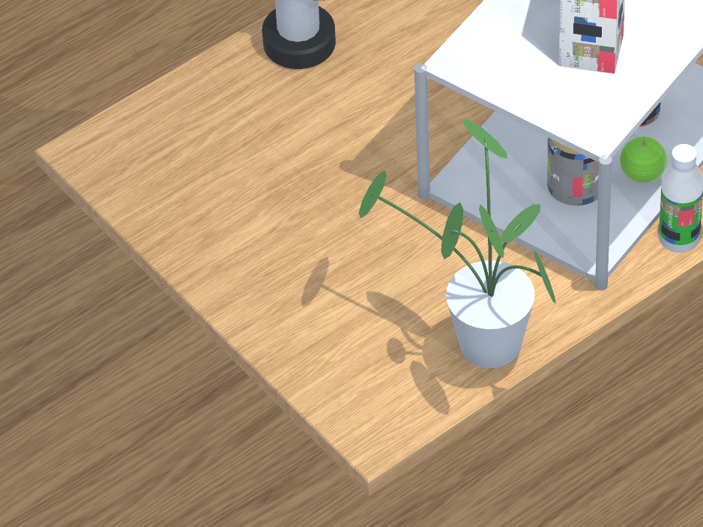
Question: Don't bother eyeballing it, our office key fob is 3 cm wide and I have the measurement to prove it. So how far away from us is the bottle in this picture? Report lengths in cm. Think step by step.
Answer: Physical size ~ 5.0 cm
Endpoints: (661, 197), (701, 199)
Size in pixels = sqrt((701 - 661)**2 + (199 - 197)**2) = 40 px
Focal length ~ 3480 px
Distance from the camera = focal length * physical size / size in pixels = 3480 * 5.0 / 40 = 435.0 cm
